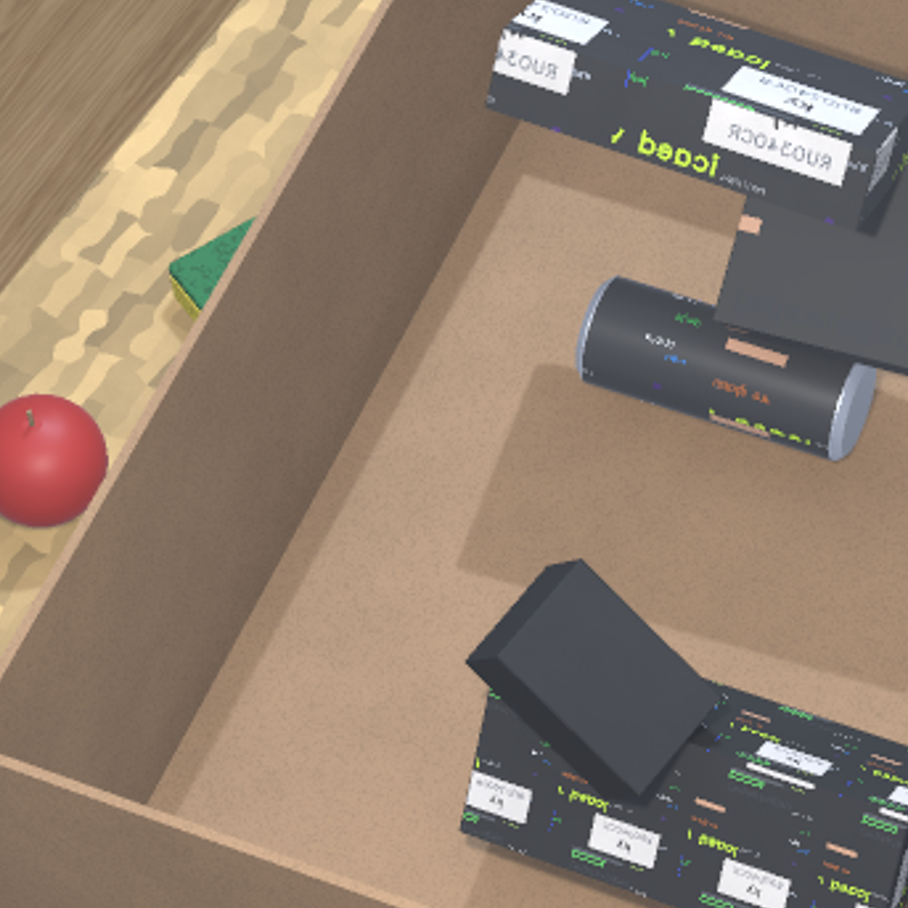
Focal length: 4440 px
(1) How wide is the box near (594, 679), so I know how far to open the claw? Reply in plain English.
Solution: I'd estimate 6 centimetres.
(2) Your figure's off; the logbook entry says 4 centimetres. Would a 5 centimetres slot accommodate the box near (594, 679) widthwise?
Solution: yes
